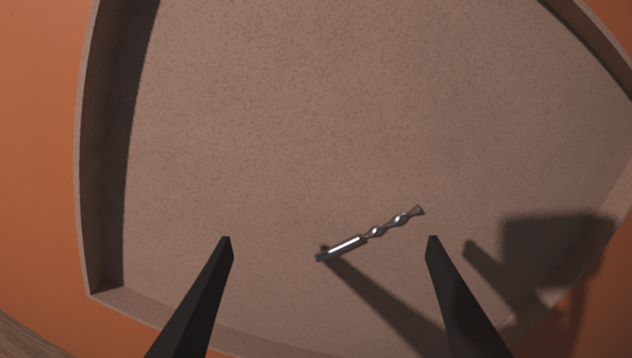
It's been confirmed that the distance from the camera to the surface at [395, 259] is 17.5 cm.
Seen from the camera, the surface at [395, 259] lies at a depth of 17.5 cm.
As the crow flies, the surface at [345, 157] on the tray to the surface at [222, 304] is 13.3 cm.
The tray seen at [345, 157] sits 14.6 cm from the camera.
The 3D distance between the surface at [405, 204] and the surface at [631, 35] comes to 18.3 cm.
